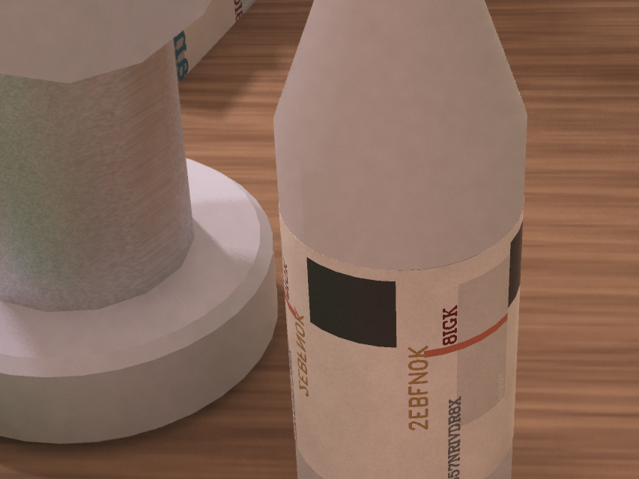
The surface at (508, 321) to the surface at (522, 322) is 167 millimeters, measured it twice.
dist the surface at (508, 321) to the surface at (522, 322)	167 millimeters
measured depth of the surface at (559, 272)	642 millimeters
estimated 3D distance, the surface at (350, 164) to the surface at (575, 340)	230 millimeters
